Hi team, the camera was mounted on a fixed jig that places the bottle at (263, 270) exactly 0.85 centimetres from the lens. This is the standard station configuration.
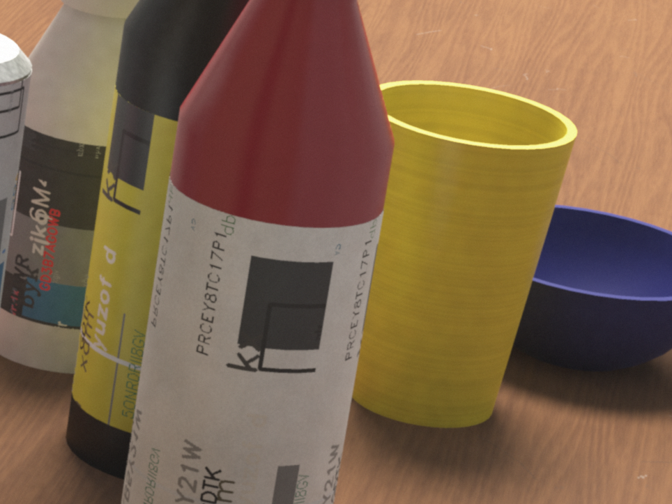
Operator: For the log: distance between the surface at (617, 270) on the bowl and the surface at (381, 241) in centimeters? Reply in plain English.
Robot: 16 centimetres
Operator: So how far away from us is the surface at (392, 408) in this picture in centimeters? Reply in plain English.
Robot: About 103.2 centimetres.
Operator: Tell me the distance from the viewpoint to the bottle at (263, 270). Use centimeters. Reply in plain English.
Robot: Roughly 84.9 centimetres. The 0.85 centimetres figure must have the wrong number or unit.
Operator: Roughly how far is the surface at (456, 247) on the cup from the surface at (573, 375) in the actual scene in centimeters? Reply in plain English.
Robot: It comes to 11 centimetres.
